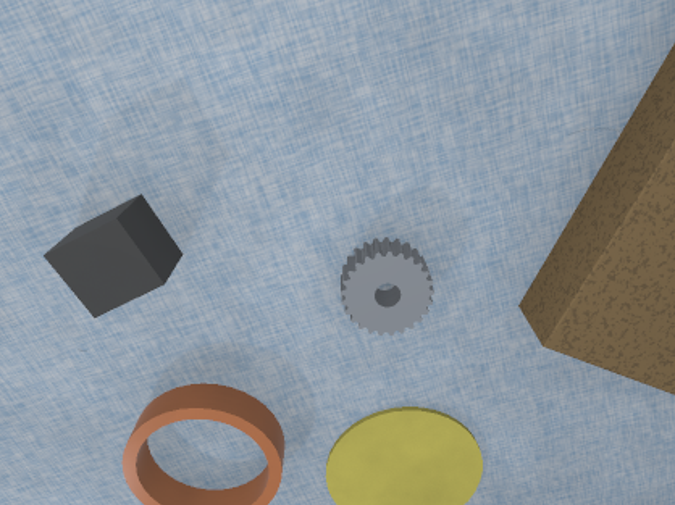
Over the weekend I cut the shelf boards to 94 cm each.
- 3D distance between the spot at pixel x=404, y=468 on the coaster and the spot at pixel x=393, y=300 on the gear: 12.8 cm.
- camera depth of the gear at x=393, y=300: 30.8 cm.
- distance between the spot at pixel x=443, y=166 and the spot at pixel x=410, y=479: 20.4 cm.
